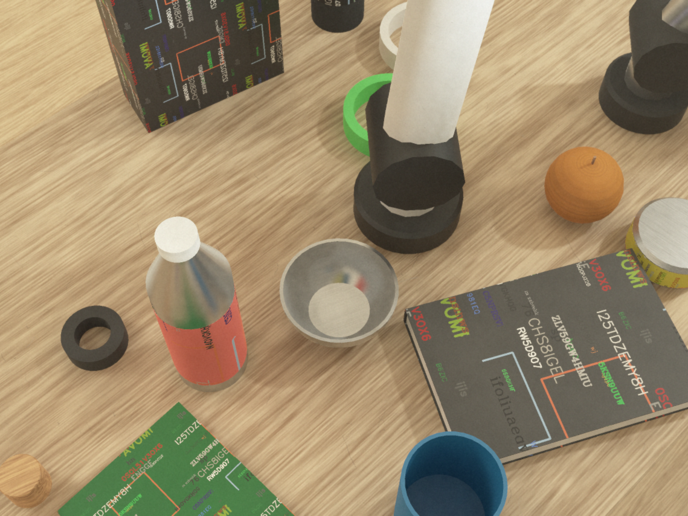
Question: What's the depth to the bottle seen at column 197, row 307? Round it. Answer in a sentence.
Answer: The range from the camera to the bottle seen at column 197, row 307 is 0.66 m.

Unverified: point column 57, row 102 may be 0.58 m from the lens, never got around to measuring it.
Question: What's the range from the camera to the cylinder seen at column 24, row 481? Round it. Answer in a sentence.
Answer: The depth of the cylinder seen at column 24, row 481 is 0.71 m.

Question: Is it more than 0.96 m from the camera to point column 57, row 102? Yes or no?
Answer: Yes.

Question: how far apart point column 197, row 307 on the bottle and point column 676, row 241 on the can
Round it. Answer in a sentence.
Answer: Going straight from point column 197, row 307 on the bottle to point column 676, row 241 on the can covers 0.45 m.

